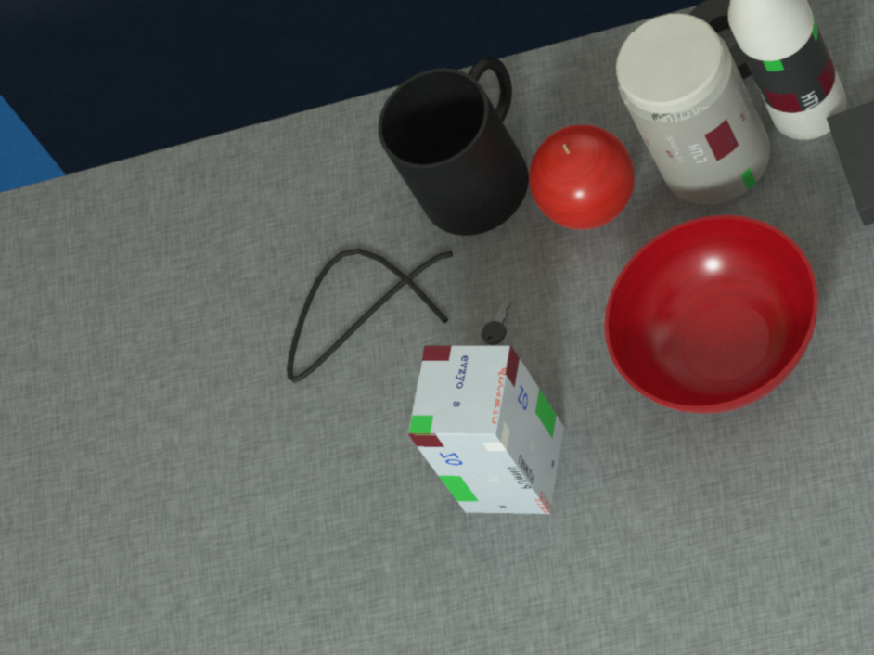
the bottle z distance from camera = 2.47 m.
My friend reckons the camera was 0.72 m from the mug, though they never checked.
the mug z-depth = 2.65 m.
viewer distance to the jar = 2.47 m.
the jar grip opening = 0.08 m.
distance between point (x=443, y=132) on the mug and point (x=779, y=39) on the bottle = 0.32 m.
